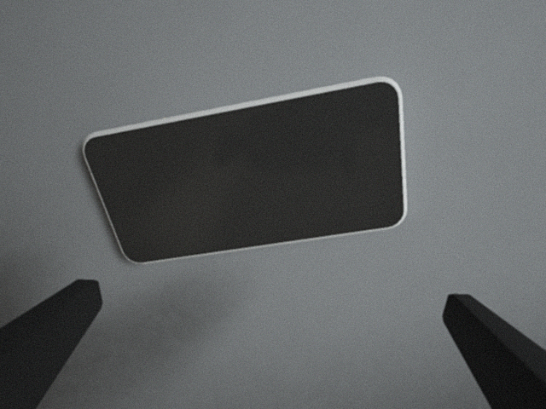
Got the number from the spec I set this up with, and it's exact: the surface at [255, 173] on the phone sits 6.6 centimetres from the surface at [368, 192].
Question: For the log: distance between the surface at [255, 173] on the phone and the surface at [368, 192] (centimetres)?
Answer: 6.6 centimetres

